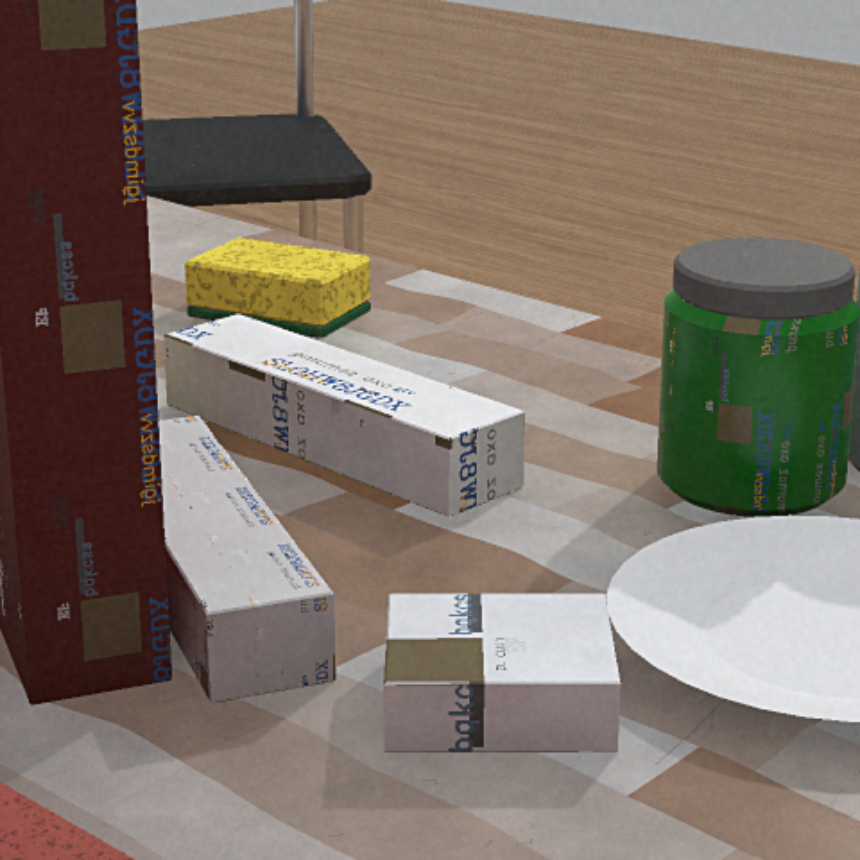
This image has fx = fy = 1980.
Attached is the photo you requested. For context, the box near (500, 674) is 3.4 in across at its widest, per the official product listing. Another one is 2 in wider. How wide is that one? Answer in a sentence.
Going by the figure you gave, it's 5.4 in.
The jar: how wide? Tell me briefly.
3.6 in
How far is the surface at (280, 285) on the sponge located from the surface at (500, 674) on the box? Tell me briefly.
19.9 in
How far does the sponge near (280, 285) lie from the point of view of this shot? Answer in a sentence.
That's 47 in.
